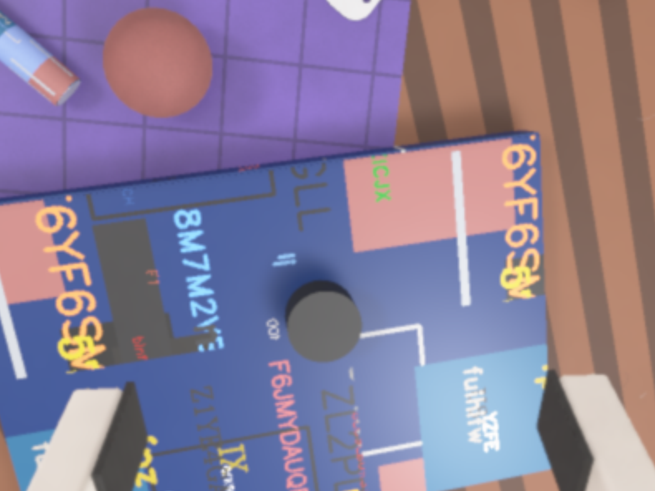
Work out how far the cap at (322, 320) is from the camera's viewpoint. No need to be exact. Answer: 27 cm
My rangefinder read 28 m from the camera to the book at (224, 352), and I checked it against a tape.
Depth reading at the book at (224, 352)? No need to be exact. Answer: About 28 cm, going by the photo. Is 28 m a typo?
